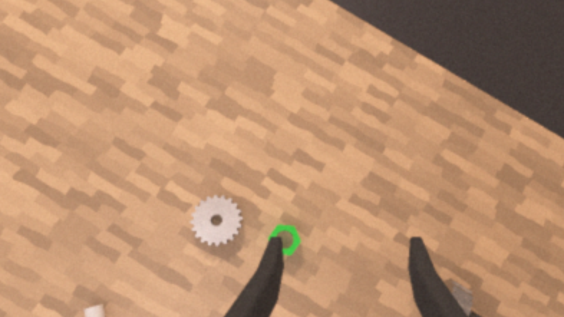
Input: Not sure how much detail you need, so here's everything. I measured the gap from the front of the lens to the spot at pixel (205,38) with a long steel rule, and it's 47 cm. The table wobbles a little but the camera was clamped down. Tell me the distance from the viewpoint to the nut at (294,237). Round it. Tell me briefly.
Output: The camera is 42 cm from the nut at (294,237).
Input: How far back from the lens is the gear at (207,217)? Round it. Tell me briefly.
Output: The depth is 43 cm.
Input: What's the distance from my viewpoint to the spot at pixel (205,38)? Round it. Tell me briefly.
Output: That's 47 cm.
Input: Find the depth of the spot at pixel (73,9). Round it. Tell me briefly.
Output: The camera is 47 cm from the spot at pixel (73,9).
